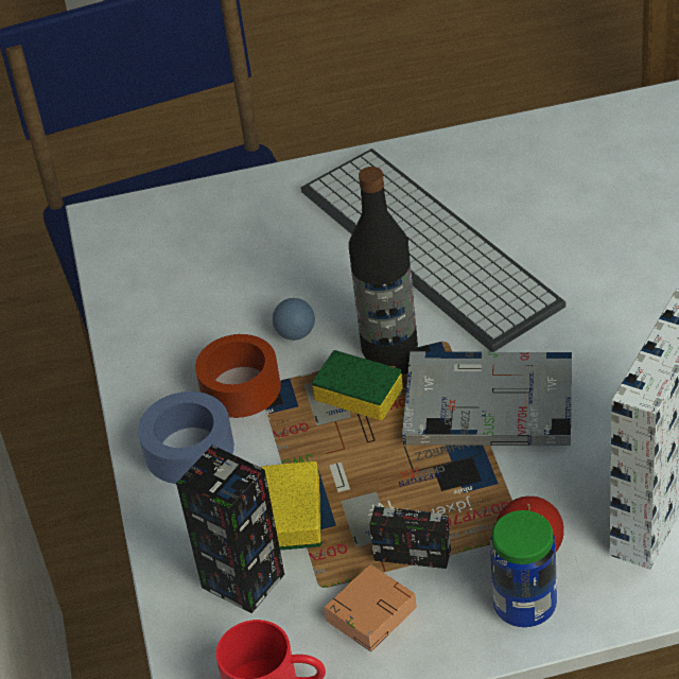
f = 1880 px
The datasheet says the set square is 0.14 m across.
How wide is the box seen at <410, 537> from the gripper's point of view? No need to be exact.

It measures about 0.1 m.

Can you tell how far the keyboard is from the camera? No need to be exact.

2.6 m.

